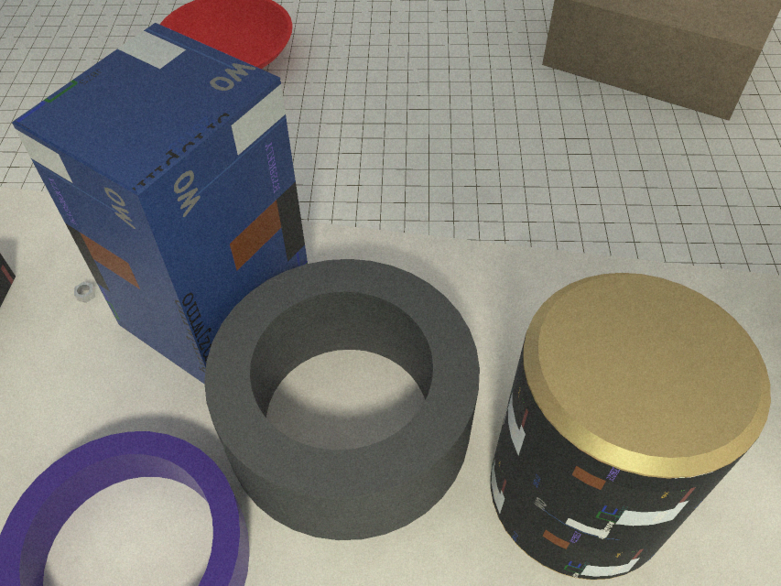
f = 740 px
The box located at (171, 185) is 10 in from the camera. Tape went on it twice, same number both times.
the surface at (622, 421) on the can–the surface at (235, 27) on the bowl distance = 16.2 in.
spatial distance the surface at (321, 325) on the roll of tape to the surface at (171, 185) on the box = 4.4 in.
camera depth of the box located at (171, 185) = 10 in.
